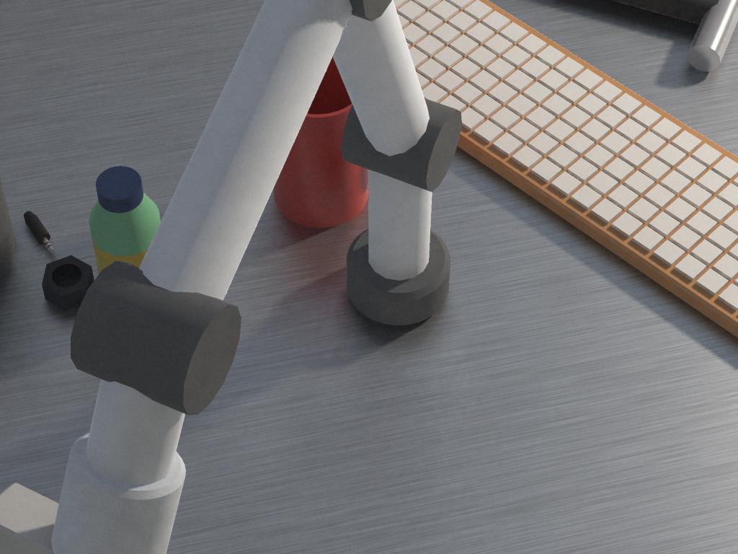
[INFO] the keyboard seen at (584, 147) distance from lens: 1293 millimeters
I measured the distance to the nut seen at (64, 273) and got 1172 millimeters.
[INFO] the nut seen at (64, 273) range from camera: 1172 millimeters
